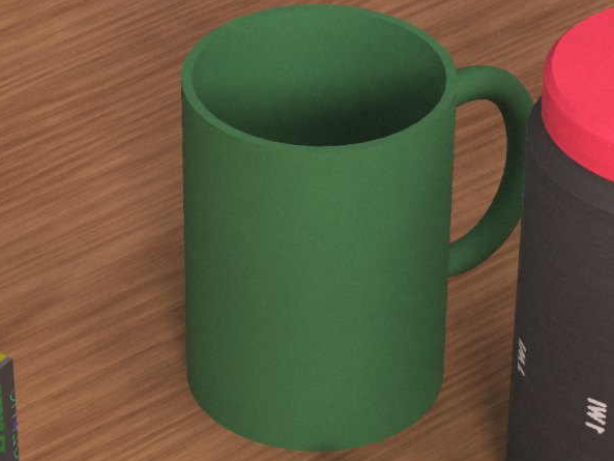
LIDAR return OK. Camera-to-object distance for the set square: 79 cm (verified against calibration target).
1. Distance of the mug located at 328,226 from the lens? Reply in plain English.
Looks like 80.2 cm.
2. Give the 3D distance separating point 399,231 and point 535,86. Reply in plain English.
Roughly 21 cm in a straight line.
